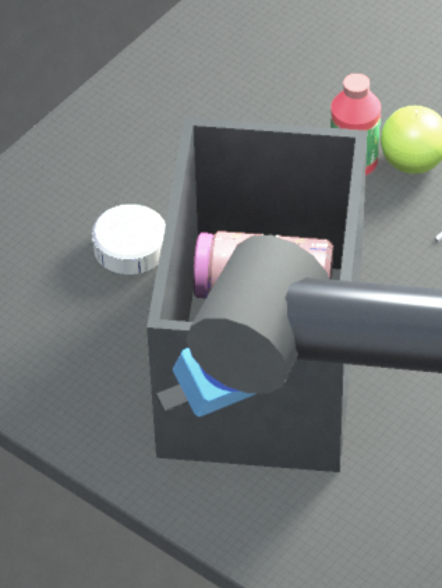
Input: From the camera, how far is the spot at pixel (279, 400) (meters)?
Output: 2.38 metres
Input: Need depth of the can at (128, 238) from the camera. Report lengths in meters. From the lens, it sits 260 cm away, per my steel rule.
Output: 2.6 metres
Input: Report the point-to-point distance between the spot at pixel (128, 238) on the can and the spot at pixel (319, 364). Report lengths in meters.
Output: 0.39 metres
